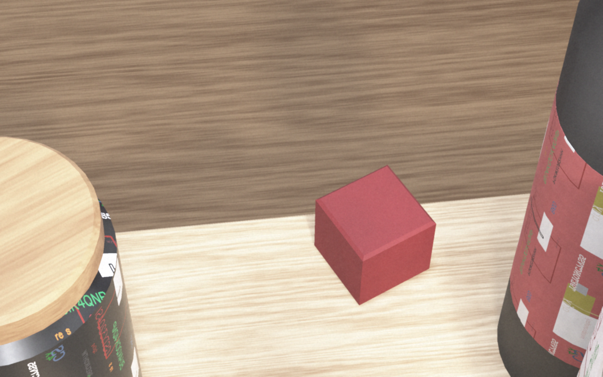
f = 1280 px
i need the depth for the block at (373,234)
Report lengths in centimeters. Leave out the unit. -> 52.9
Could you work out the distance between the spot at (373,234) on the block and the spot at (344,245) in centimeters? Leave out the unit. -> 1.4
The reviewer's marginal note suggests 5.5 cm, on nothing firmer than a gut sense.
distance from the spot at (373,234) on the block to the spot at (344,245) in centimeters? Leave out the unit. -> 1.4
